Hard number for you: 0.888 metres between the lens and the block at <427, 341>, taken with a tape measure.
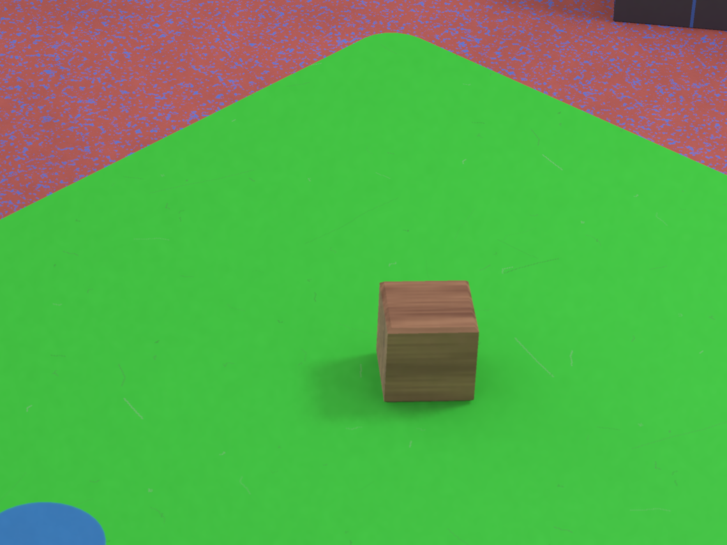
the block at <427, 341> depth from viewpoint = 0.888 metres.
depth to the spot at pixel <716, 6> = 1.146 metres.
